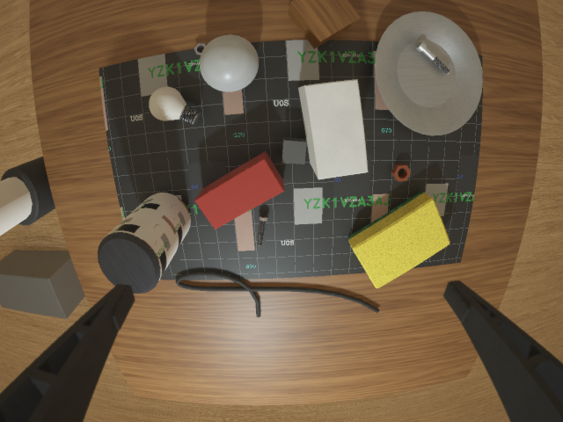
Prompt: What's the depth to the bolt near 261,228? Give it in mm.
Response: About 362mm

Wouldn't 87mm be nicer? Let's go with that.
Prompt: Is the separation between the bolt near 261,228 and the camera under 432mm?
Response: Yes

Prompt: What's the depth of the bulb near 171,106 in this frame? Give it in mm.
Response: About 284mm

